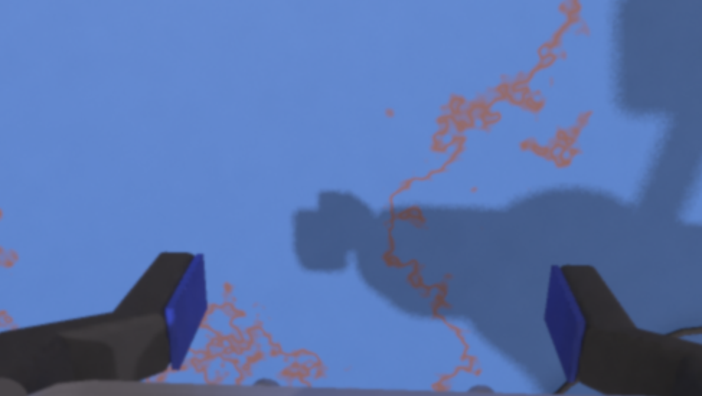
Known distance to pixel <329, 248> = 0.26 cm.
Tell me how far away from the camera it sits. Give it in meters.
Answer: 0.26 cm can't be right. It looks like about 0.26 m.
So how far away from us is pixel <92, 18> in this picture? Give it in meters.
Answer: 0.232 m.
